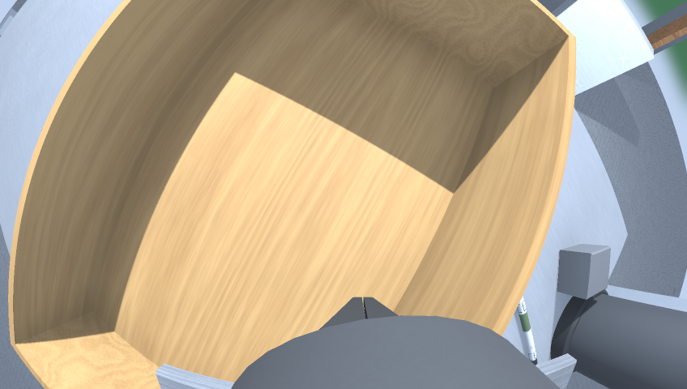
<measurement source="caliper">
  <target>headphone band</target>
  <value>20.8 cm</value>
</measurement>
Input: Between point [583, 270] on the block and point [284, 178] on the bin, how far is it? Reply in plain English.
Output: Somewhere around 23.2 cm.
